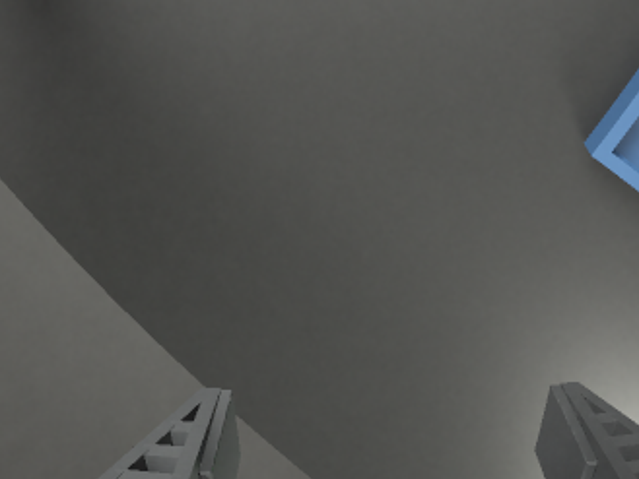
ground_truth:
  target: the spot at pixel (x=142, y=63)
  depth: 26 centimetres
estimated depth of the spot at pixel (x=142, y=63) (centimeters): 26
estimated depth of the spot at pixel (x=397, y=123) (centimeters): 25
